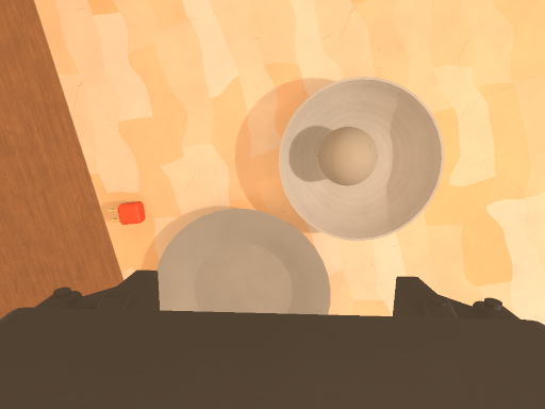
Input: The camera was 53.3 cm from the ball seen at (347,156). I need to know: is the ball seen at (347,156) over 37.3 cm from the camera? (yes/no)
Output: Yes.
